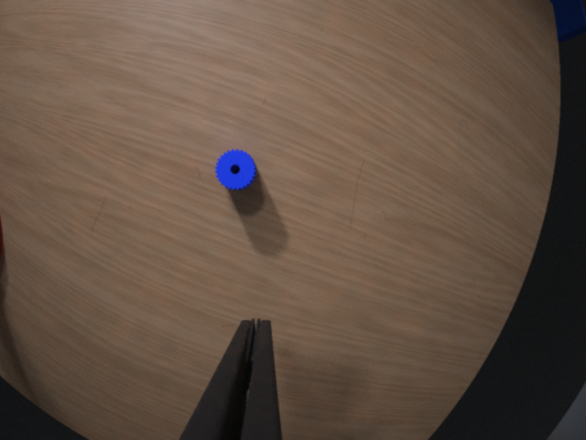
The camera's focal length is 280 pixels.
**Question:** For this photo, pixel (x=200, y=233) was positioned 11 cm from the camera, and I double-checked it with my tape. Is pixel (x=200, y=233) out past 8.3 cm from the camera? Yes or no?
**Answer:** Yes

